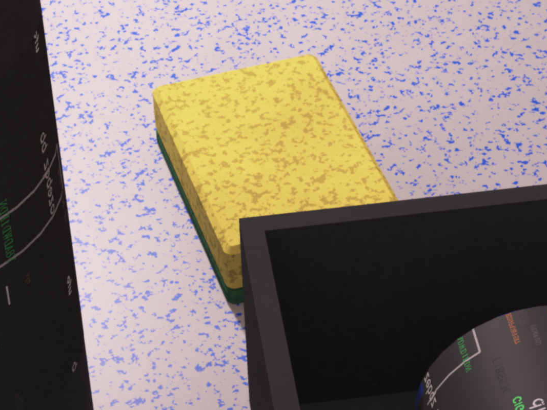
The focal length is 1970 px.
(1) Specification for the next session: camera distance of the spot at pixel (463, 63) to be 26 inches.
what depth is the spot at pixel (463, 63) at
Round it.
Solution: roughly 29 inches
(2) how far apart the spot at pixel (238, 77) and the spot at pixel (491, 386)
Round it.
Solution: roughly 8 inches
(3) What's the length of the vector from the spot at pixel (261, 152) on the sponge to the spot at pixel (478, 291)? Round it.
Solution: roughly 4 inches
